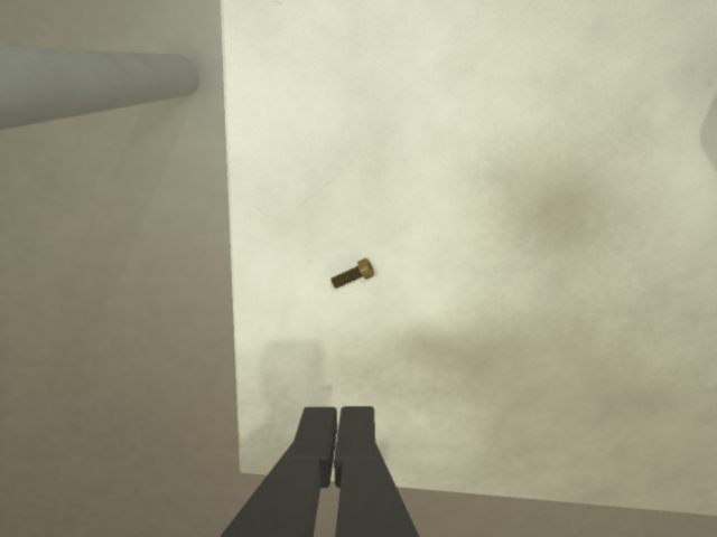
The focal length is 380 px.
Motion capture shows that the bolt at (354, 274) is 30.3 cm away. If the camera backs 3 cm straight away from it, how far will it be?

33.3 cm

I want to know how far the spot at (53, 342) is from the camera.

176.7 cm

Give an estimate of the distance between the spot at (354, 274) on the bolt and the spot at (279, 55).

16 cm

